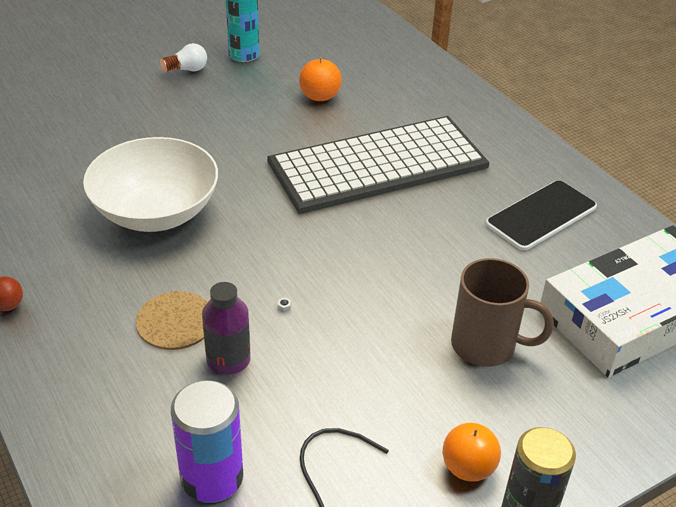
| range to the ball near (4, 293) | 1.135 m |
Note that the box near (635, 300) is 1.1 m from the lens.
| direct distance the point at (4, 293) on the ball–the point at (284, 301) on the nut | 0.33 m |
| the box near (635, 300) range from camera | 1.1 m |
